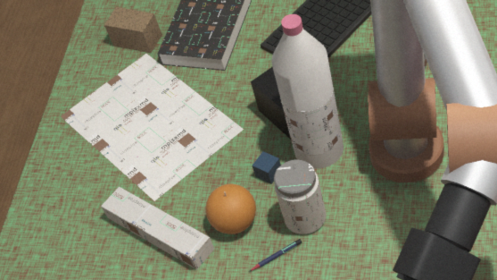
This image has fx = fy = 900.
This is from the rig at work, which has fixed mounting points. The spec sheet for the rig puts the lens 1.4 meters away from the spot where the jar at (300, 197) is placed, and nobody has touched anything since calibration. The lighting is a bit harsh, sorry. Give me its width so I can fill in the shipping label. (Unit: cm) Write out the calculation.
Distance ≈ 140.0 cm (given)
Endpoints: (279, 202), (320, 191)
Apparent size = √((320 - 279)² + (202 - 191)²) = 42 px
Physical size = distance · apparent size / focal length = 140.0 · 42 / 900 = 6.5 cm
